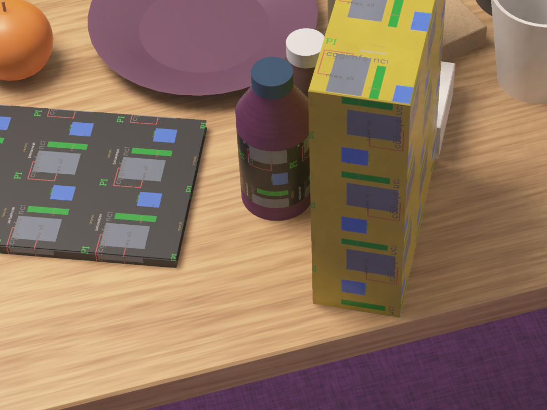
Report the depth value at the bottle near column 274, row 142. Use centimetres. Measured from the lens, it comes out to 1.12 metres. 112 cm
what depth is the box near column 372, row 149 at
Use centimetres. 99.3 cm
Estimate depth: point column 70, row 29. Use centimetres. 133.3 cm
